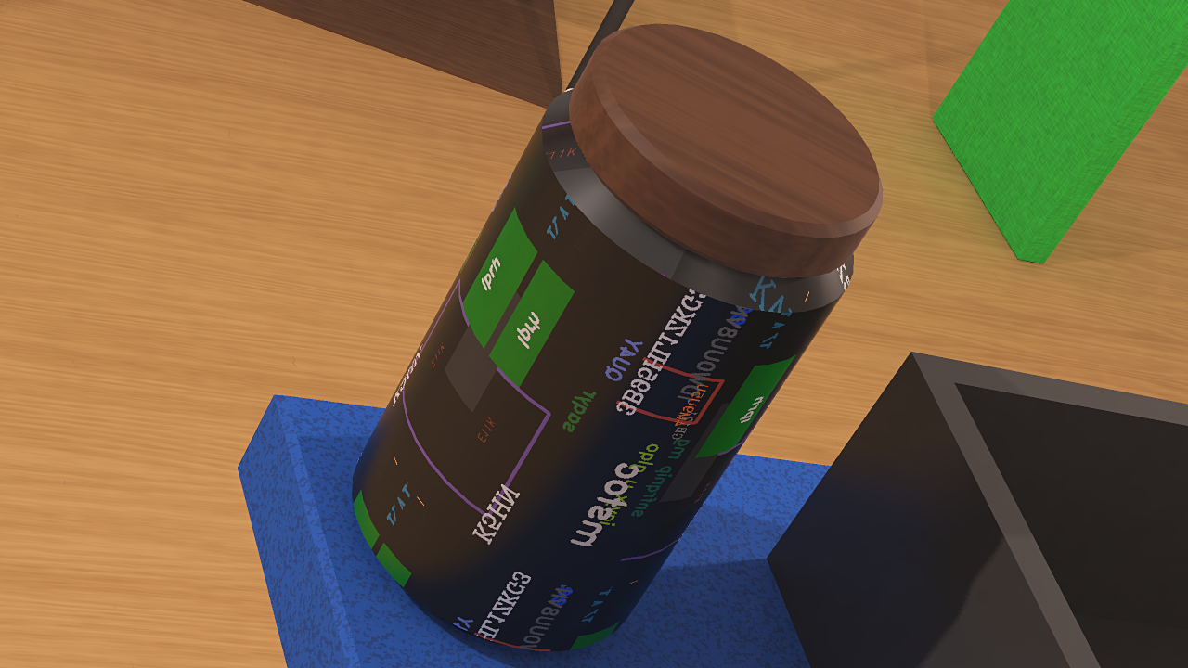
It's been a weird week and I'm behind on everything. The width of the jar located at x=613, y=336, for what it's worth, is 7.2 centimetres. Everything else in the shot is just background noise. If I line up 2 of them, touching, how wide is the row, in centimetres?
14.4 centimetres
